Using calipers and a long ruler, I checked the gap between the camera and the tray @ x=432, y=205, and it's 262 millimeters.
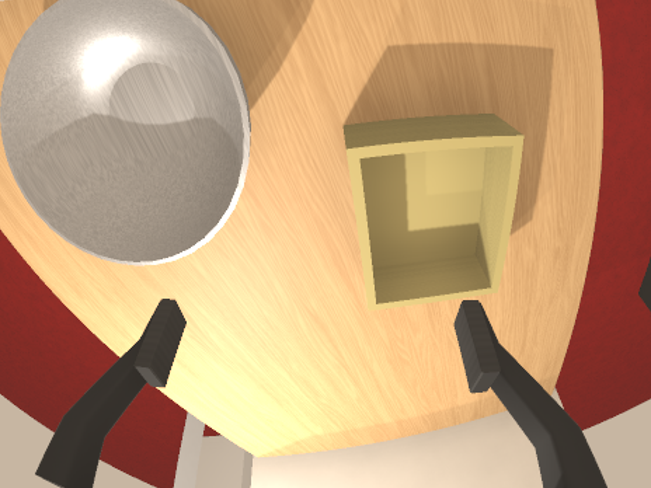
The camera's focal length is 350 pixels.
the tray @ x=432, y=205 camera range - 262 millimeters.
